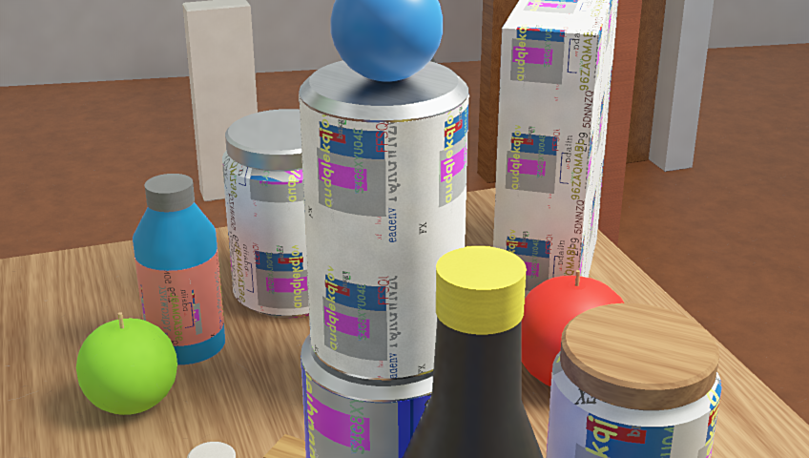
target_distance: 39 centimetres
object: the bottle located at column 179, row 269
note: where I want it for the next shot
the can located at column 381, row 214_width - 6 centimetres
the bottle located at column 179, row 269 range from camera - 69 centimetres
